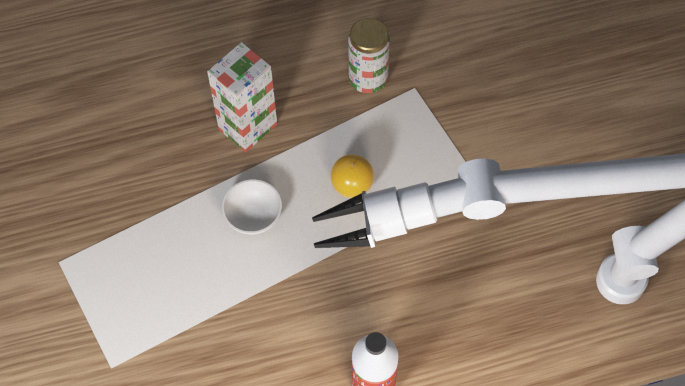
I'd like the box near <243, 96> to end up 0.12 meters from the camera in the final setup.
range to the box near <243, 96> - 1.96 meters.
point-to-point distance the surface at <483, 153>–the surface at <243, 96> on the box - 0.43 meters.
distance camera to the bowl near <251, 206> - 2.05 meters.
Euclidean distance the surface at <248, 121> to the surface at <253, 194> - 0.12 meters.
